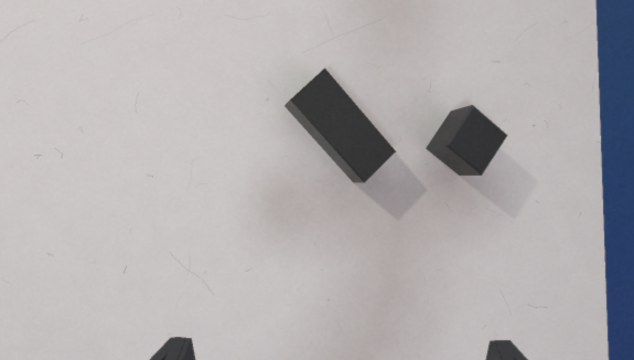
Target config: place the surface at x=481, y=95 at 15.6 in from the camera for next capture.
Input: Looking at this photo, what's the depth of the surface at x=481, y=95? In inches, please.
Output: I'd say 15.2 in.
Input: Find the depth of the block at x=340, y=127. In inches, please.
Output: Depth: 13.1 in.
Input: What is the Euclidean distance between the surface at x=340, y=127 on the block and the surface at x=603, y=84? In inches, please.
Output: About 59.8 in, straight-line.
